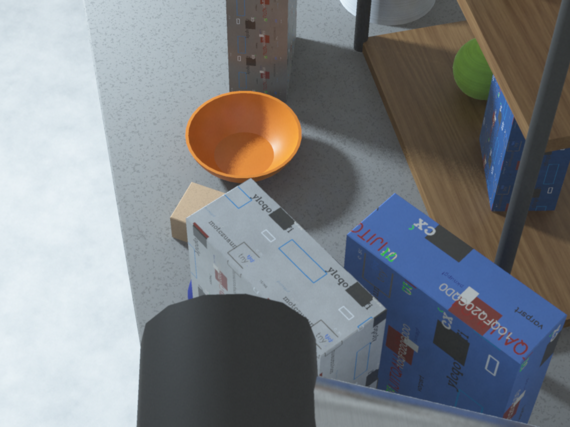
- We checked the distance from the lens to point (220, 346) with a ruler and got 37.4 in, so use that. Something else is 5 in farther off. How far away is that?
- 42.4 in
